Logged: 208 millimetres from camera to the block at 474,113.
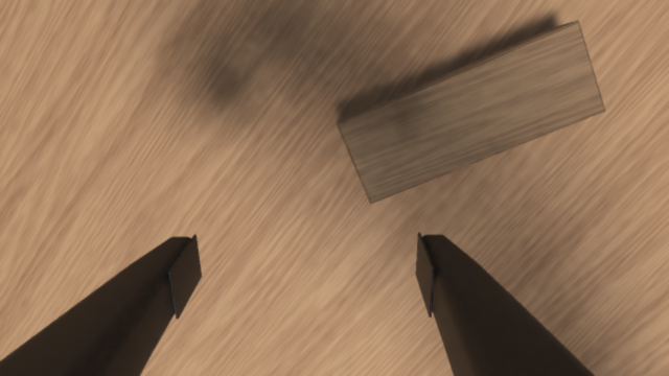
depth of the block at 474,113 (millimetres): 208
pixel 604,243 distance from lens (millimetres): 245
